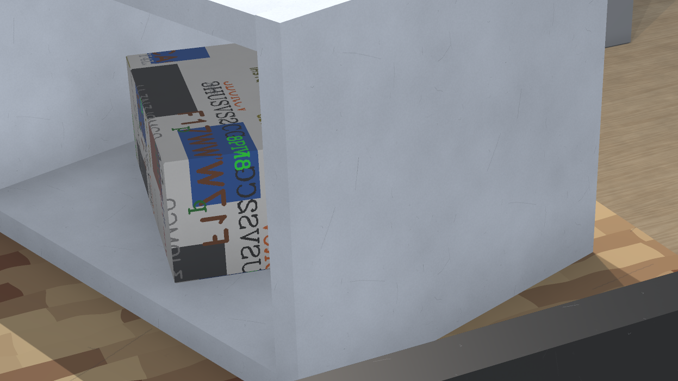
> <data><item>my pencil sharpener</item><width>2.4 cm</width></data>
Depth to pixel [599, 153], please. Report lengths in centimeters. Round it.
283 cm
